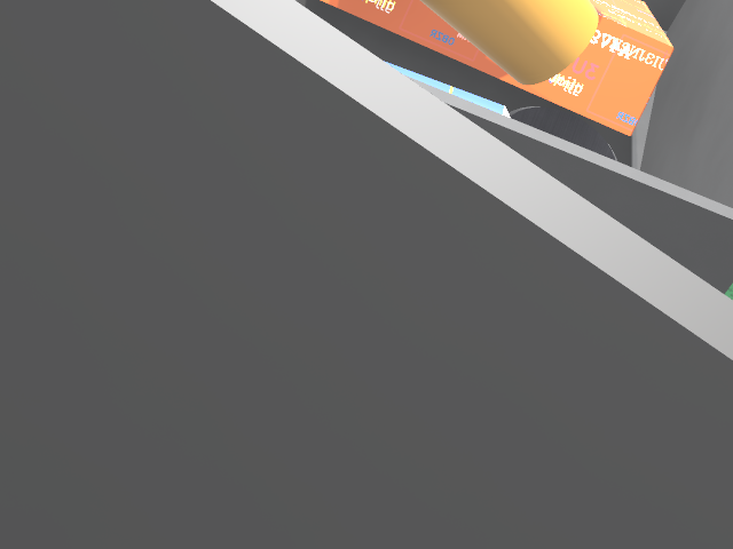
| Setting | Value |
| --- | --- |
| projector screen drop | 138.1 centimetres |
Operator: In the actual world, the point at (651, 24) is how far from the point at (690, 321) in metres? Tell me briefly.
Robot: Straight line: 0.688 meters.
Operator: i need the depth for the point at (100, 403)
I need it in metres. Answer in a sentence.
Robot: I'd say 0.707 meters.
